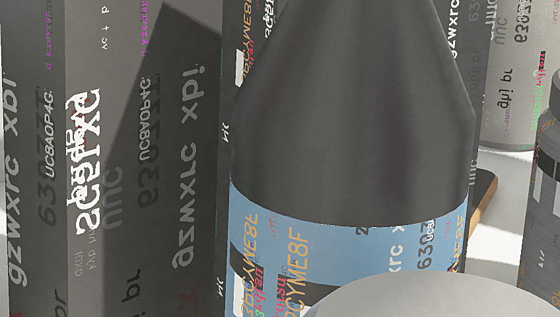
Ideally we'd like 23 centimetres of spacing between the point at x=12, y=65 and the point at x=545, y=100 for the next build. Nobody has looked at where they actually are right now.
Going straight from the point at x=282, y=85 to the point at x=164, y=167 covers 17 centimetres.
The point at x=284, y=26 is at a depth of 33 centimetres.
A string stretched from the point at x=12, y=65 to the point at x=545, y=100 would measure 36 centimetres.
